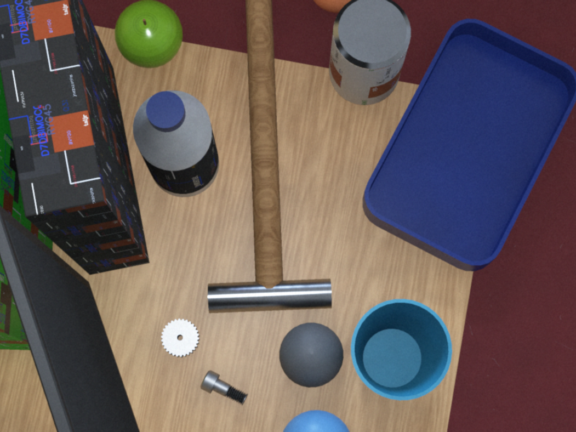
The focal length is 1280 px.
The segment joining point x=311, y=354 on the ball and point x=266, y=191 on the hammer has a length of 15.8 cm.
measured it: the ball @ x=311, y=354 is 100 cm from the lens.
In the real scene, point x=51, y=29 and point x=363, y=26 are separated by 26.7 cm, point to point.
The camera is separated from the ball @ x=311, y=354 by 100 cm.
